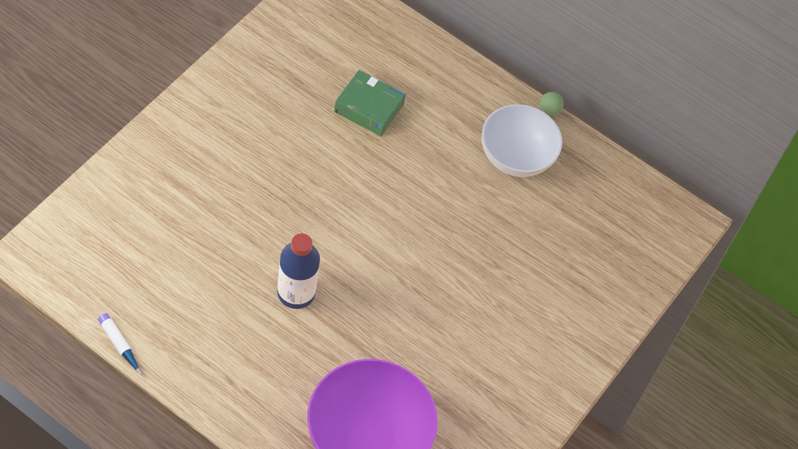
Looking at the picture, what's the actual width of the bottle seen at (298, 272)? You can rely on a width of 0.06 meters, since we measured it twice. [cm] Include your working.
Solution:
True size ≈ 6.0 cm (given)
Answer: 6.0 cm
